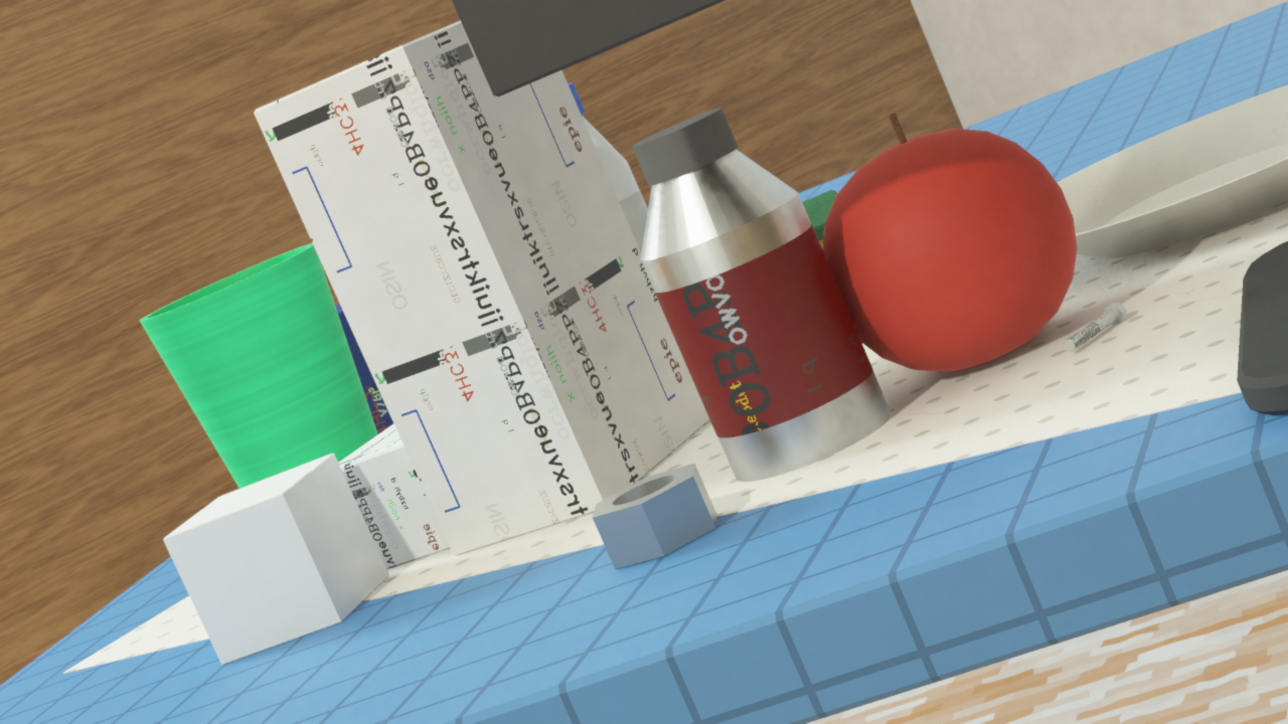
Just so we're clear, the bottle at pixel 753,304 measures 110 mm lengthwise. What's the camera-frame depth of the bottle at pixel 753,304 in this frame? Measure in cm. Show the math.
Actual size = 11.0 cm (your figure)
Edge pixels: (676, 125), (819, 459)
Apparent size = sqrt((819 - 676)^2 + (459 - 125)^2) = 363 px
Focal length: about 2700 px
Depth = focal length * actual size / apparent size = 2700 * 11.0 / 363 = 81.8 cm
